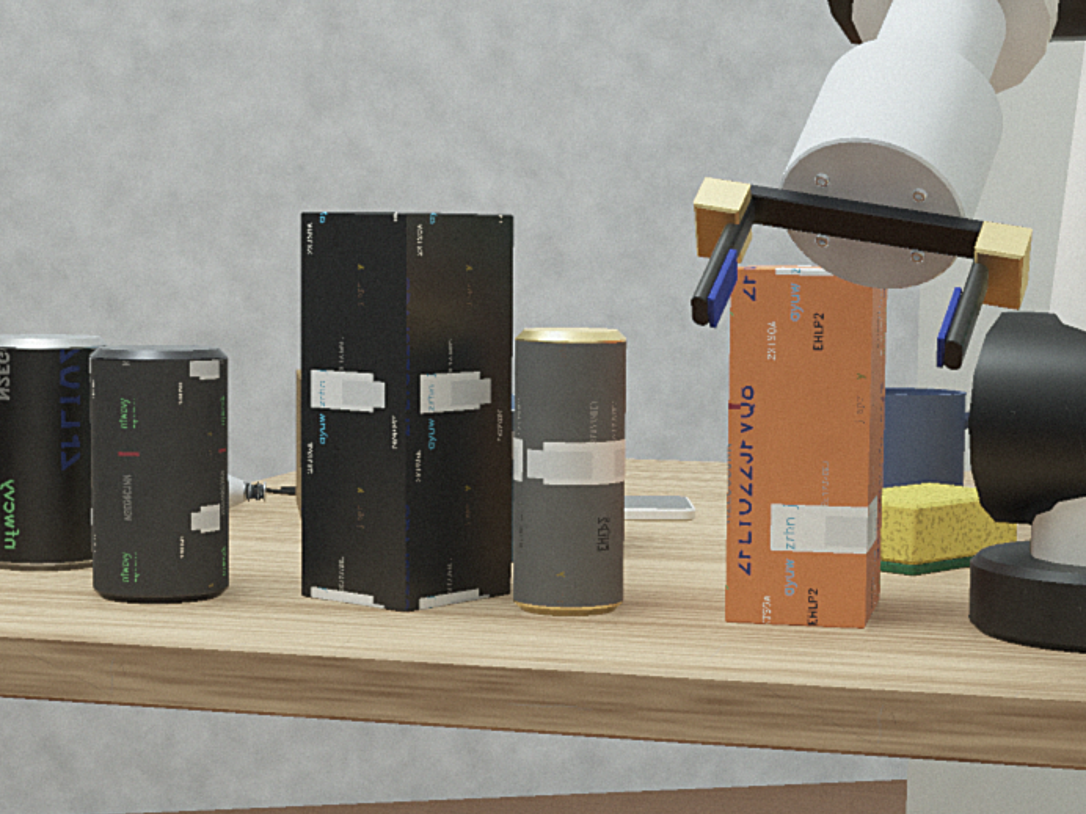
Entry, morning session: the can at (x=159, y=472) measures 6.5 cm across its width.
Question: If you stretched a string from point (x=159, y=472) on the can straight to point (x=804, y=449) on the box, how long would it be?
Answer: Roughly 30.7 cm.

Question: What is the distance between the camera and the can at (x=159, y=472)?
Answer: Roughly 108.1 cm.

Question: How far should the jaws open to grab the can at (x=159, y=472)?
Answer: 6.5 cm.

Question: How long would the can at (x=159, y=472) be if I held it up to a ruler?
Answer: Roughly 12.3 cm.

